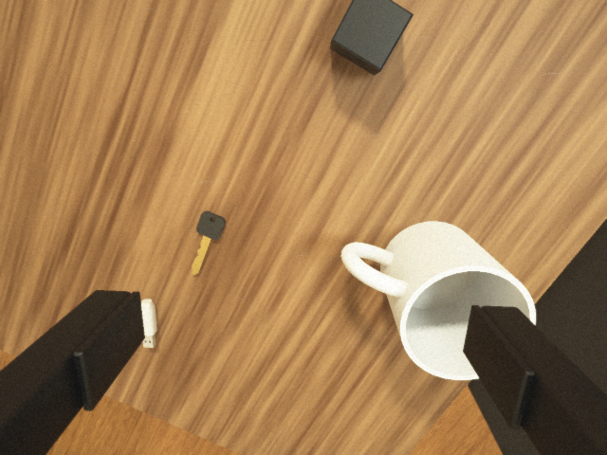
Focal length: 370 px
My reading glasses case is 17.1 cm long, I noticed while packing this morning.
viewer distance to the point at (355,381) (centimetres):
31
